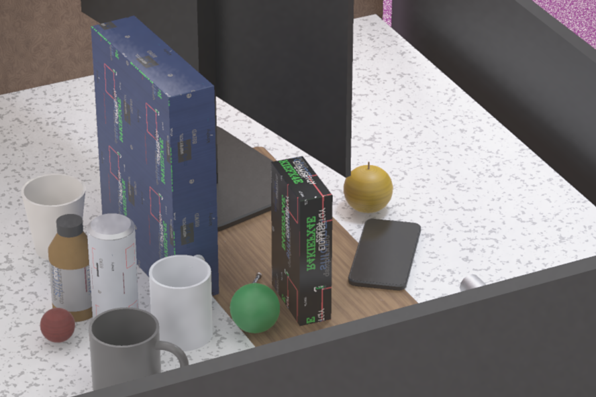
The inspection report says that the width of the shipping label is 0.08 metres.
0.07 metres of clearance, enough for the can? yes
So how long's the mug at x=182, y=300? ~0.11 metres
